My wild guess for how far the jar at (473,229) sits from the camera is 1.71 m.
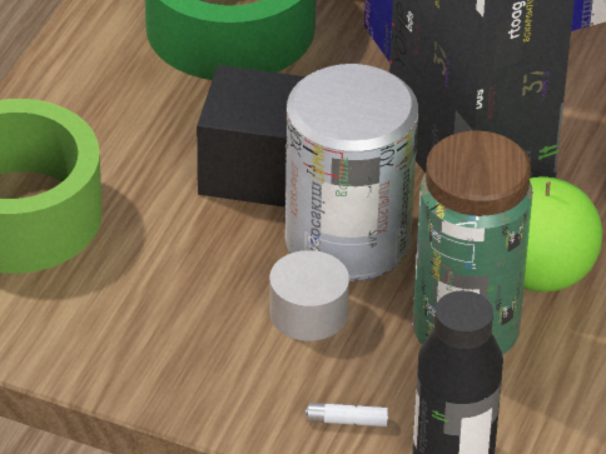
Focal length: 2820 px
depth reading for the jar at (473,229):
1.52 m
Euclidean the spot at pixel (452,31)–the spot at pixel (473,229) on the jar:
0.15 m
